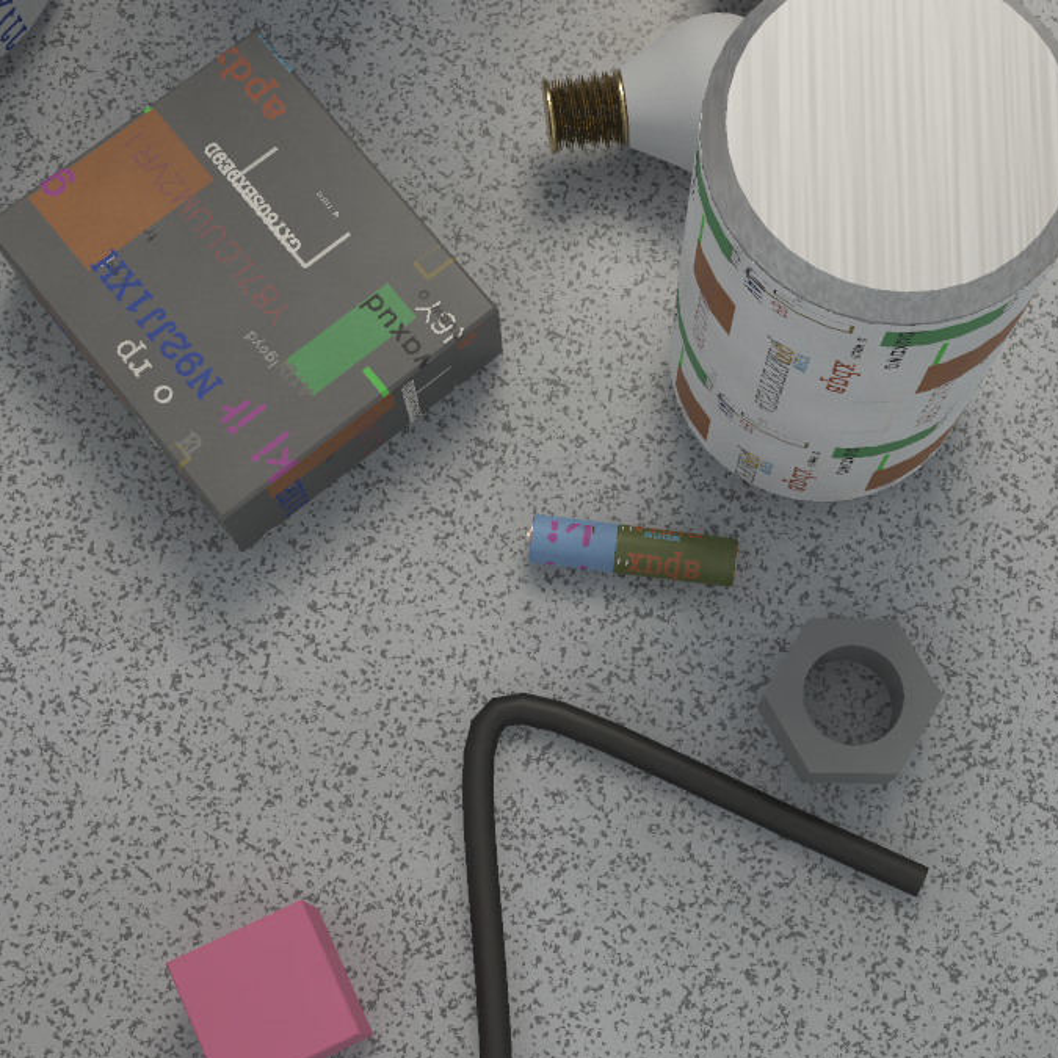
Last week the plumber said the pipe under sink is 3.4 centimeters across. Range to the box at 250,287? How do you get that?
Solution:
Physical span ≈ 7.2 cm
Edge pixels: (114, 393), (381, 175)
Span in the image = sqrt((381 - 114)^2 + (393 - 175)^2) = 345 px
Focal length ≈ 2080 px
Depth = focal length * physical span / span in the image = 2080 * 7.2 / 345 = 43.4 cm
